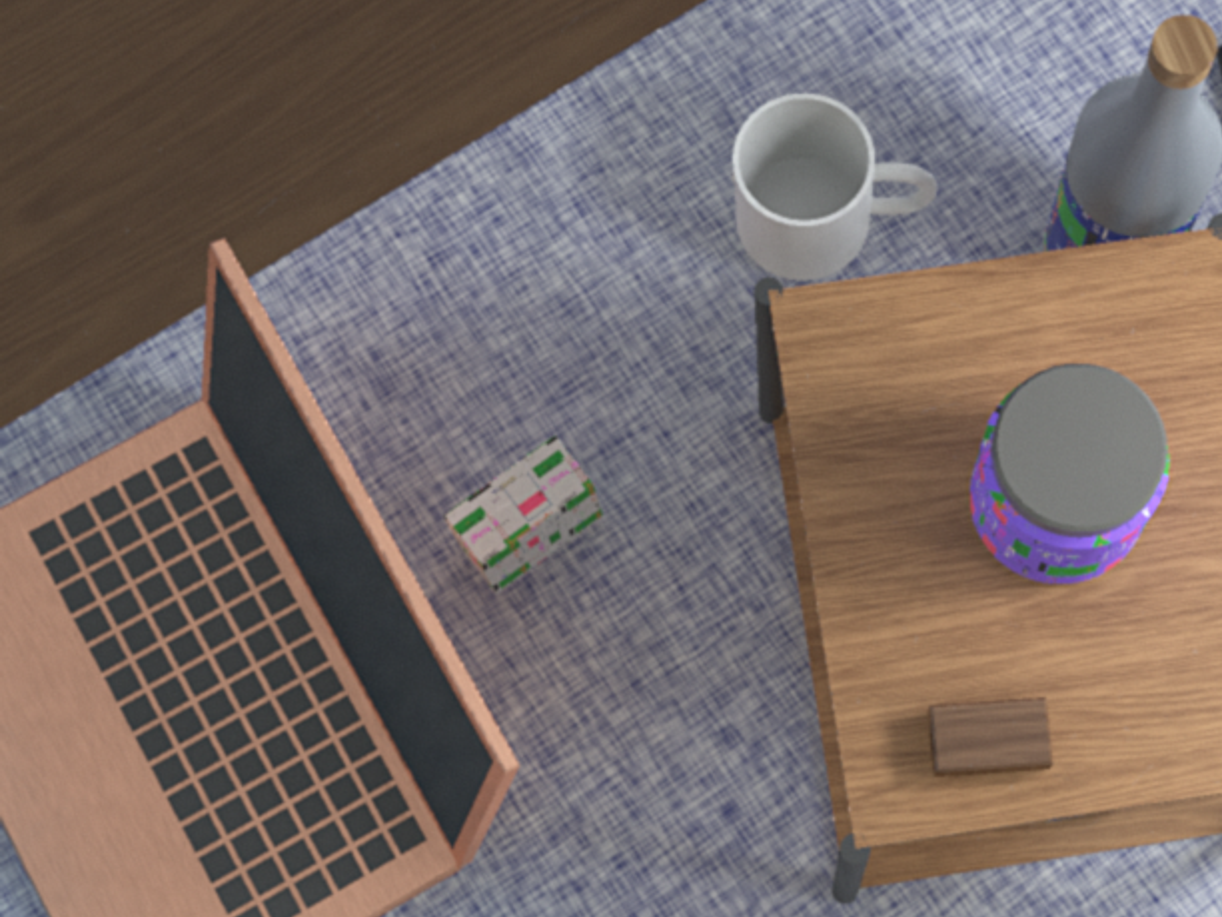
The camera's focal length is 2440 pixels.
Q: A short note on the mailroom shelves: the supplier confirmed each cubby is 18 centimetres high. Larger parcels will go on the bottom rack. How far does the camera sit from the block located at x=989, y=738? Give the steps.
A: Physical size ≈ 5.4 cm
Edge pixels: (932, 741), (1049, 732)
Size in the image = √((1049 − 932)² + (741 − 732)²) = 117 px
Distance = focal length × physical size / size in the image = 2440 × 5.4 / 117 = 112.6 cm
